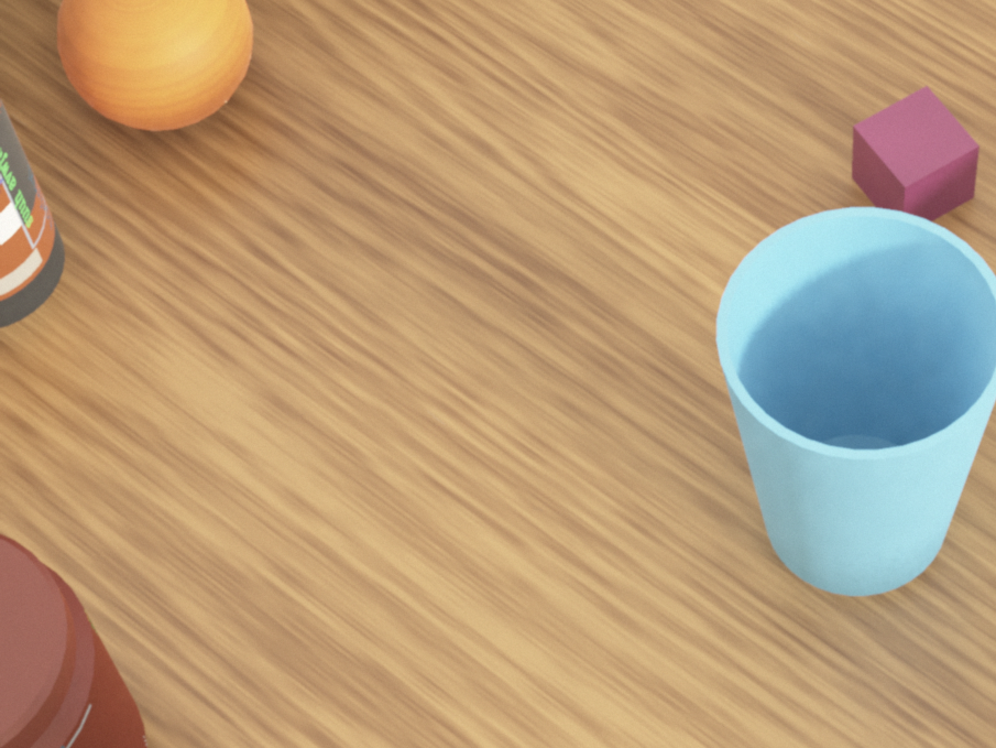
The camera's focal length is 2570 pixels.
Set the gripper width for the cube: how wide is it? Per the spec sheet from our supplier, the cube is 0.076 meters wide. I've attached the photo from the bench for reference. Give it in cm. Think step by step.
True size ~ 7.6 cm (as stated)
There's nothing to calculate: the width is 7.6 cm.
